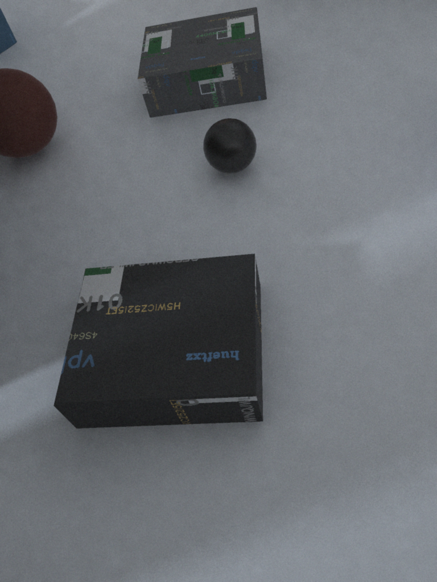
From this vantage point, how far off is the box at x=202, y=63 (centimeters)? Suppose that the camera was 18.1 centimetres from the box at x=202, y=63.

18.1 centimetres

